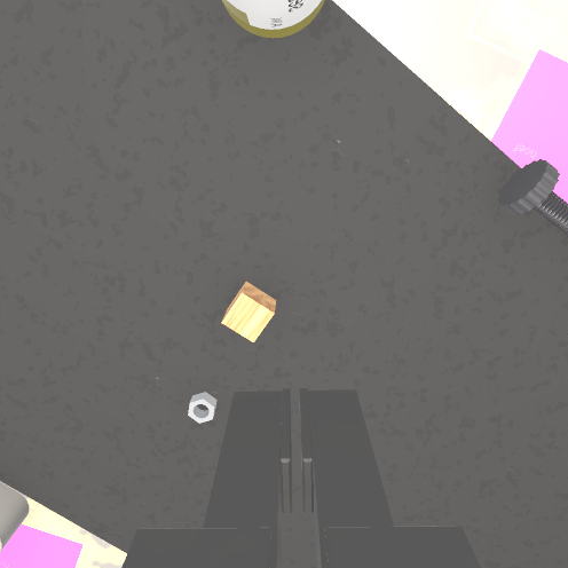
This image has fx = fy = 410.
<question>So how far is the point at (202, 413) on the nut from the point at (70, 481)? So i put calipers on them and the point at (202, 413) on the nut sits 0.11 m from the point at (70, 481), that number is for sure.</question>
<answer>I get 0.11 m.</answer>
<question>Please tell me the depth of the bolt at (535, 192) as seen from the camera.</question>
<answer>The camera is 0.19 m from the bolt at (535, 192).</answer>
